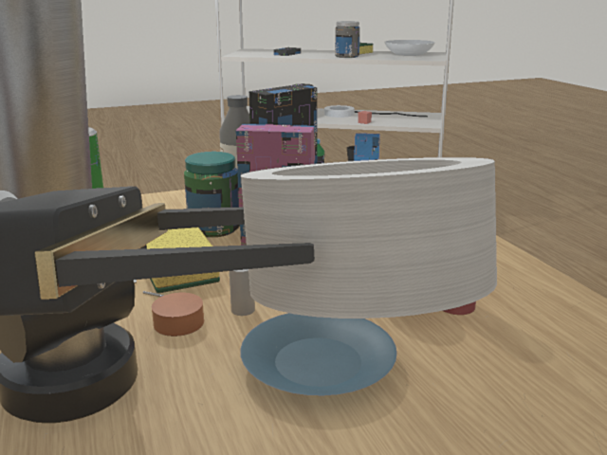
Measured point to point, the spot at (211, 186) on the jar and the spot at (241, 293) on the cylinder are 22.3 centimeters apart.
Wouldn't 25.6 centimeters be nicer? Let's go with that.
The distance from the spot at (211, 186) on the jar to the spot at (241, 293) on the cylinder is 22.3 centimeters.
